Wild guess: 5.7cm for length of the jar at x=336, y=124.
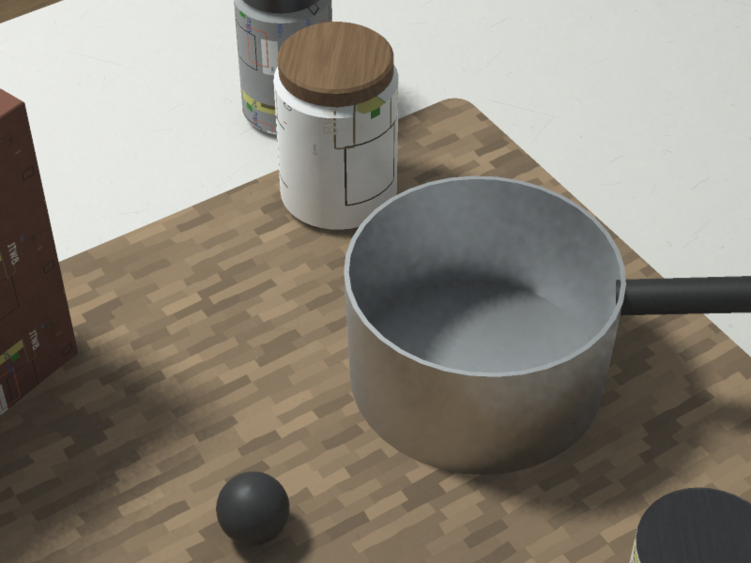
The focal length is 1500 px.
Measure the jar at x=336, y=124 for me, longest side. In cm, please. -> 14.4
